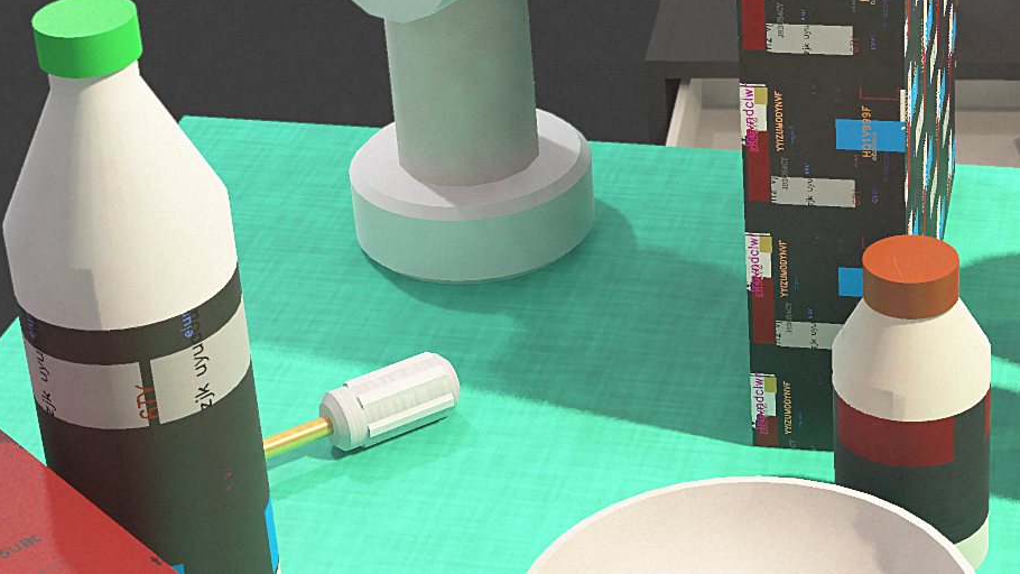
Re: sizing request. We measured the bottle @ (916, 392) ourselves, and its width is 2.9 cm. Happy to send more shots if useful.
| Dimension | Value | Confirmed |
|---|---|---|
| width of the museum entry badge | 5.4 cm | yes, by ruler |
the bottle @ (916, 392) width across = 2.9 cm
